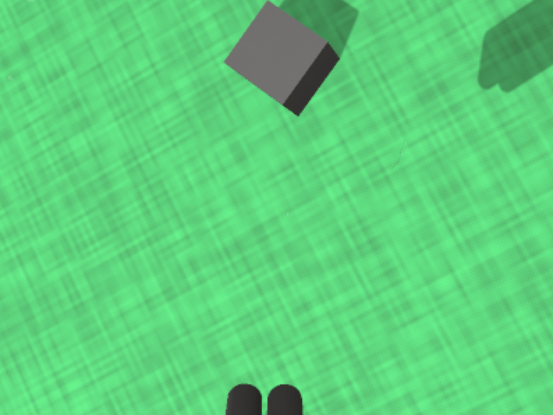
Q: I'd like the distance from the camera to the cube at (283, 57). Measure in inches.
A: 11.1 inches
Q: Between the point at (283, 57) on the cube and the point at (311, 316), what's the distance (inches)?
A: 3.5 inches
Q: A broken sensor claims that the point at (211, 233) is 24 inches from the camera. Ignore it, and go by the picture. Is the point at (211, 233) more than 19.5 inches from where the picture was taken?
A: no
